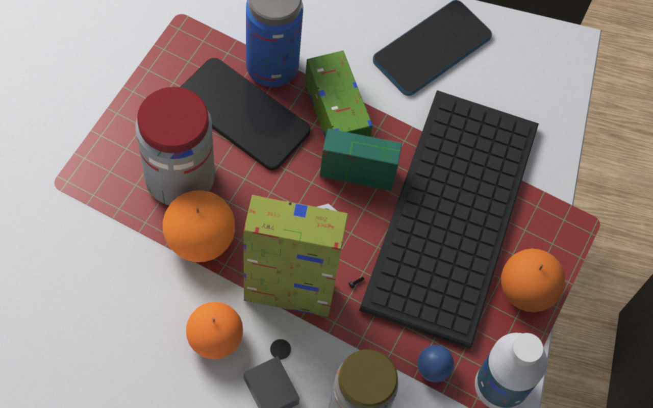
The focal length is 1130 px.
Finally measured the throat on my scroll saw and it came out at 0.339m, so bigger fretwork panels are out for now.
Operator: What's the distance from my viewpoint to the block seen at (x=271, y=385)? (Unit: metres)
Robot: 1.195m
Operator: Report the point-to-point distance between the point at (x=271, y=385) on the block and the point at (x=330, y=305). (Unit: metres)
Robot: 0.107m
